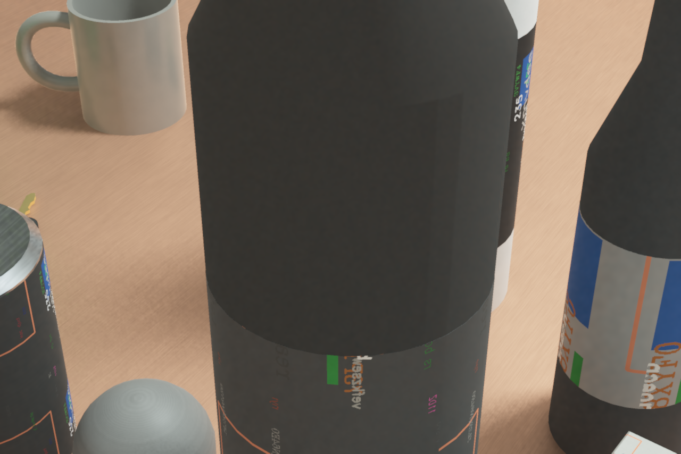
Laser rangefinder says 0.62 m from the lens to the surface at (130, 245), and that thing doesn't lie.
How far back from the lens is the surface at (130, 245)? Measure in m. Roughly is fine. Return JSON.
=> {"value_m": 0.62}
